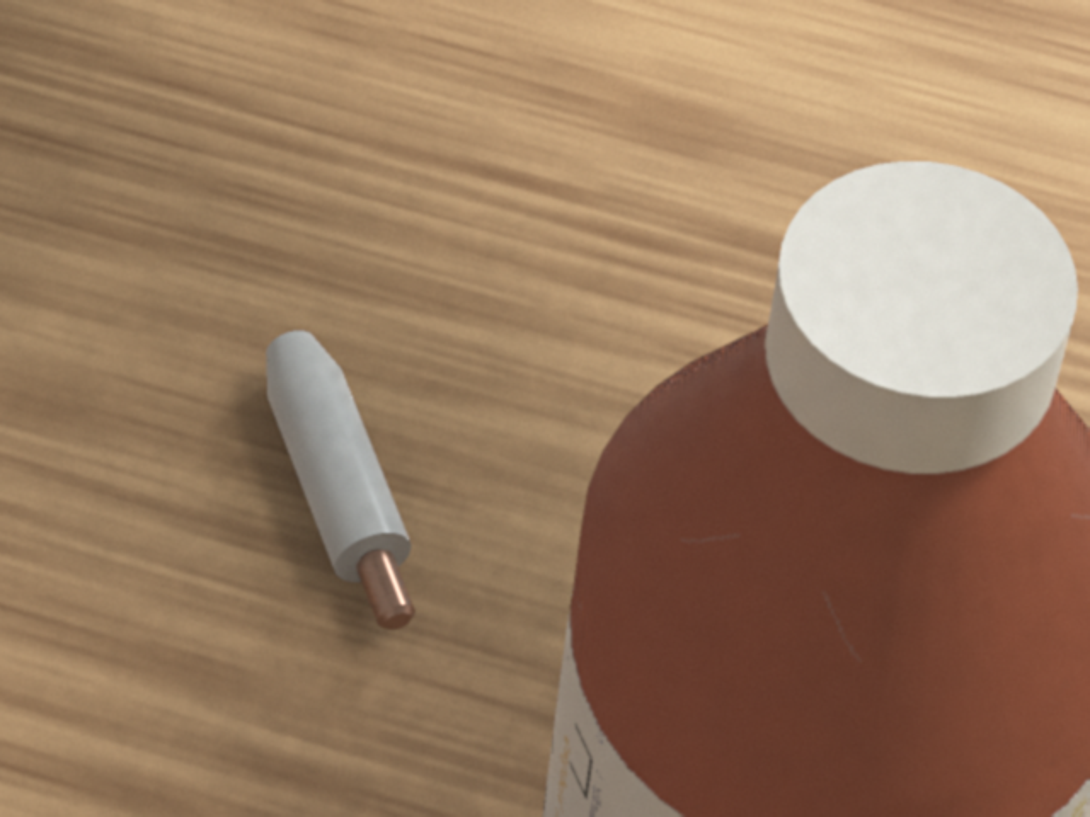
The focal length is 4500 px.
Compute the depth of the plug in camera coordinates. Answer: 24.3 inches
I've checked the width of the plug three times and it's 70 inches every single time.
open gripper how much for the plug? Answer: I think there's been a mix-up: it looks like 0.4 inches, not 70 inches.
